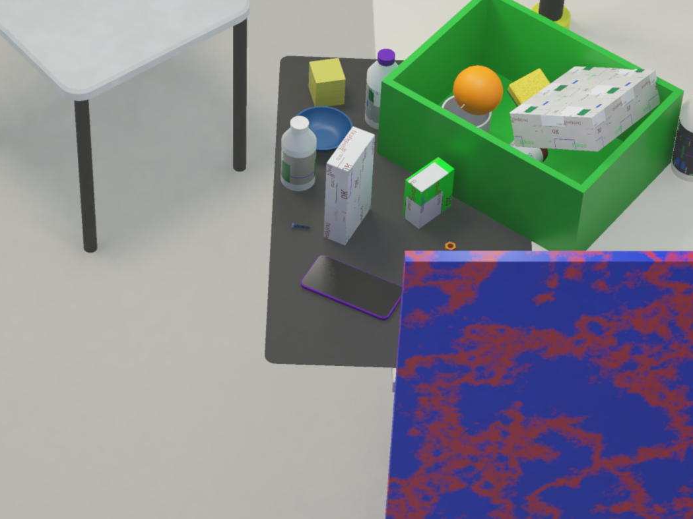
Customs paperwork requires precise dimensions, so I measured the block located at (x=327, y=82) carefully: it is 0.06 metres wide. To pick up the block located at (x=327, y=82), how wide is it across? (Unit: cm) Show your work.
True span ≈ 6.0 cm (from the question)
Answer: 6.0 cm
